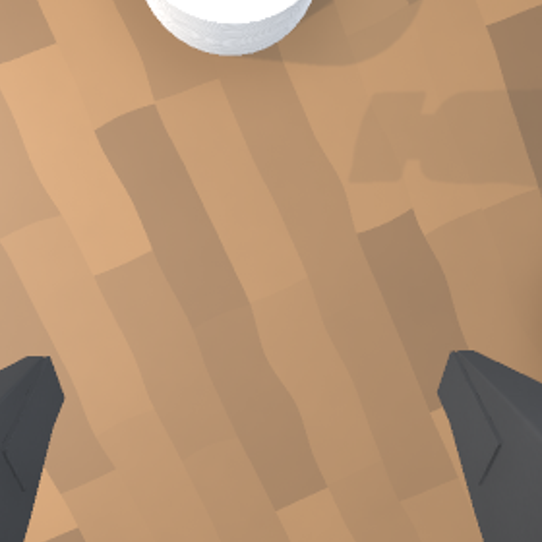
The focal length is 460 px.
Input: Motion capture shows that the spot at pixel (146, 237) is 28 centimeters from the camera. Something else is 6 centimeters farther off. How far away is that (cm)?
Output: 34 centimeters
